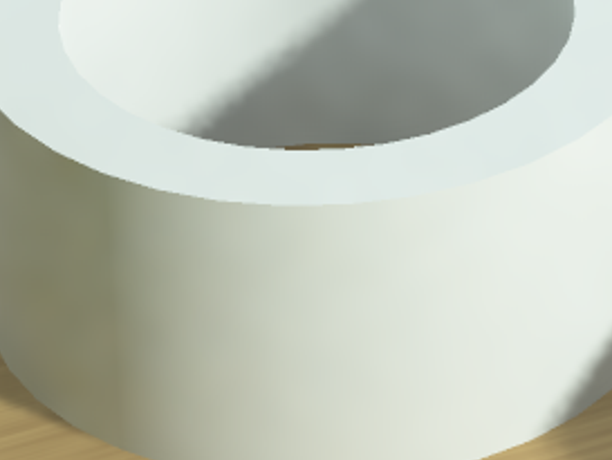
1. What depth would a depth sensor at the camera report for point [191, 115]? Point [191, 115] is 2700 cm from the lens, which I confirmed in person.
I think there's been a mix-up: it looks like 78.3 cm, not 2700 cm.
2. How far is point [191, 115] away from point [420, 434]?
about 8.9 cm
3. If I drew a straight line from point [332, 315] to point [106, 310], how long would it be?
about 3.4 cm
